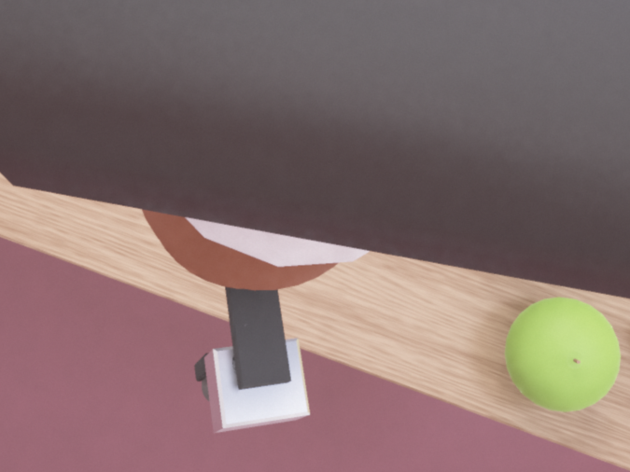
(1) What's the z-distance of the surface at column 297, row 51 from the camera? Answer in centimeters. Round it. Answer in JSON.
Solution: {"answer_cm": 12}
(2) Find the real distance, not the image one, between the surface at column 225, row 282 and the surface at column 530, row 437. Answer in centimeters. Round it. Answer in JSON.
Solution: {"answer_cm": 147}
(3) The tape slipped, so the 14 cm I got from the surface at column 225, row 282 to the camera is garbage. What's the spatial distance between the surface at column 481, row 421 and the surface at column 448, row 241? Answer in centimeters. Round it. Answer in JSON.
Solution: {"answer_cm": 155}
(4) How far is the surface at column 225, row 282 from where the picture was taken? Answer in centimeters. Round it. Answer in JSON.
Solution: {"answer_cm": 26}
